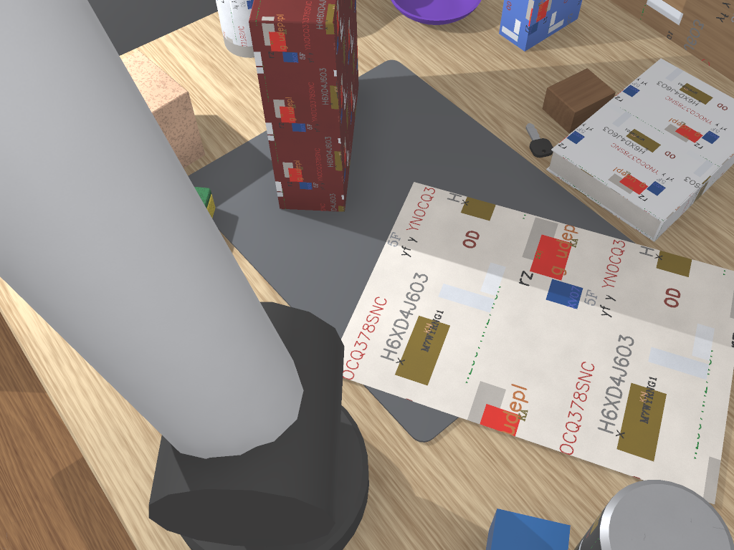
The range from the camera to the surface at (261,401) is 40 cm.
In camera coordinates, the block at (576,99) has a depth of 75 cm.
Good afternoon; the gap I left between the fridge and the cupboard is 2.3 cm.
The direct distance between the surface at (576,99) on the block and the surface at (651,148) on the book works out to 9 cm.
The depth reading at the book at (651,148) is 71 cm.
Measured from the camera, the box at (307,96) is 60 cm away.
